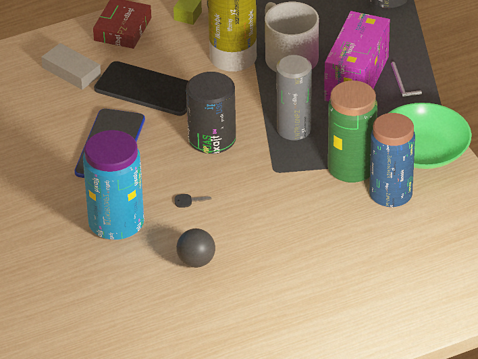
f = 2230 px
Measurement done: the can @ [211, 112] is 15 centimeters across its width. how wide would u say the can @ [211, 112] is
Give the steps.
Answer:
Actual size = 15.0 cm (your figure)
There's nothing to calculate: the width is 15.0 cm.
